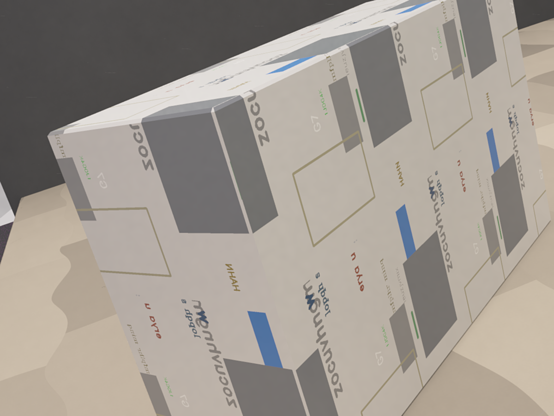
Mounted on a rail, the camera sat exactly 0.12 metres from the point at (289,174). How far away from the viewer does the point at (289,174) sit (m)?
0.12 metres

